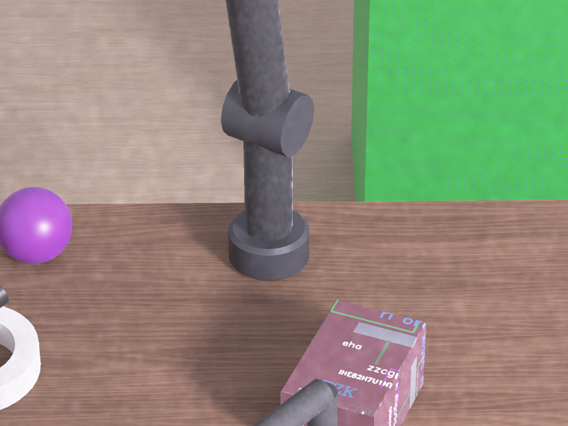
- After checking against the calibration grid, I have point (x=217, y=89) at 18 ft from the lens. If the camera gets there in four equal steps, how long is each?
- 4.5 ft
